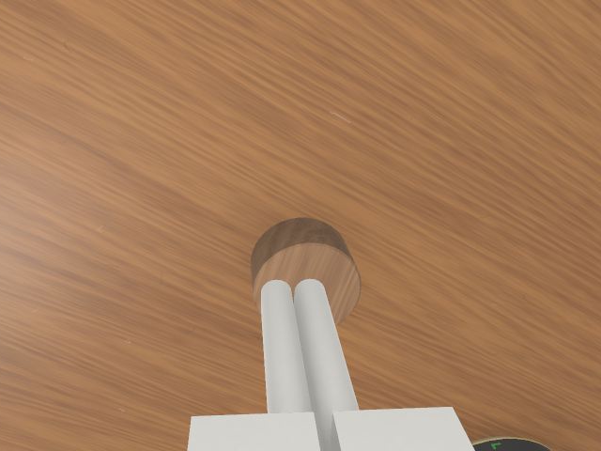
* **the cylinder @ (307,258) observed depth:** 0.16 m
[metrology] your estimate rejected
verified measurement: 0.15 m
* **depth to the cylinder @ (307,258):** 0.15 m
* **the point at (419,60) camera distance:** 0.15 m
